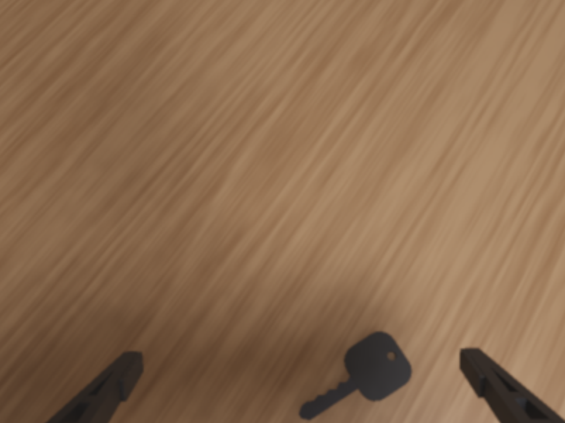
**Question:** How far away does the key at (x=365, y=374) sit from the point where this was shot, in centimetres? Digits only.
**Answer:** 23.1

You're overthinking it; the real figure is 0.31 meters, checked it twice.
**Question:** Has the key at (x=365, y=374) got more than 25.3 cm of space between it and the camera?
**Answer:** yep

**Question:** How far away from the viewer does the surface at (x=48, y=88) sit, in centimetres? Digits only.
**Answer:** 41.8

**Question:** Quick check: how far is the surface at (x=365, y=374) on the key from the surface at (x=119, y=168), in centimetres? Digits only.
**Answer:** 23.2

